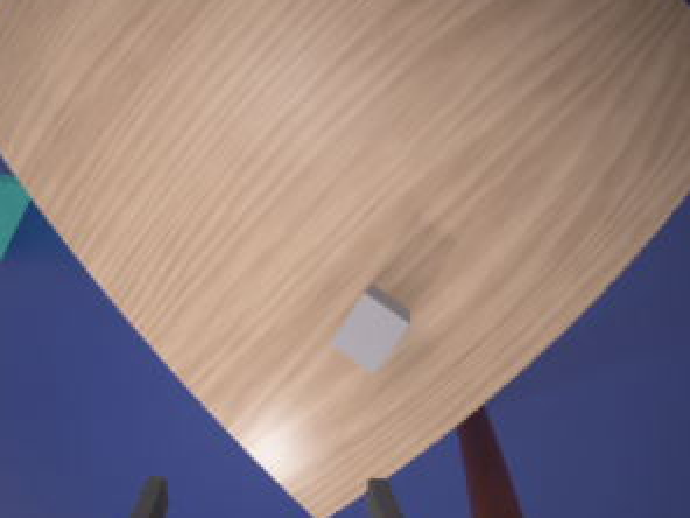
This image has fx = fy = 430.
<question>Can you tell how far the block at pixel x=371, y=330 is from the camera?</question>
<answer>40.4 cm, roughly.</answer>
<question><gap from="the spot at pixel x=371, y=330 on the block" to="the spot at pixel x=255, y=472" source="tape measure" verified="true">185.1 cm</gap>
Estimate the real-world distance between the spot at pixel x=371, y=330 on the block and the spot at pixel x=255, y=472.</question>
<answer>You said it's 185.1 cm.</answer>
